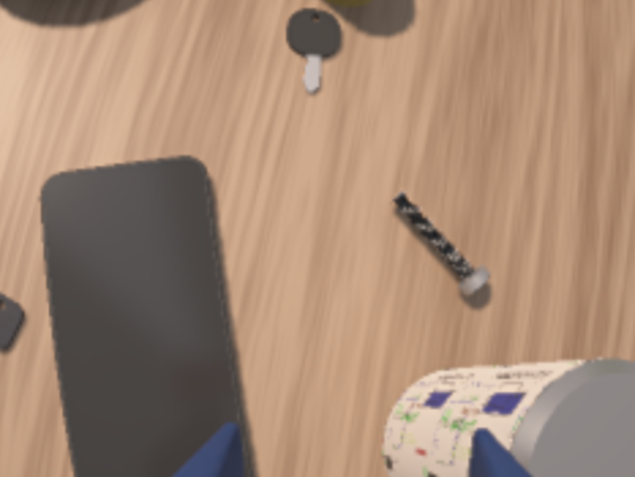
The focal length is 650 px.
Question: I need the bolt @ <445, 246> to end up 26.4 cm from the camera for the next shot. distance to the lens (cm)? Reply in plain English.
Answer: Somewhere near 27.4 cm.

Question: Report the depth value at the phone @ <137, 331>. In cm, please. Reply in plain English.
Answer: Somewhere near 24.7 cm.

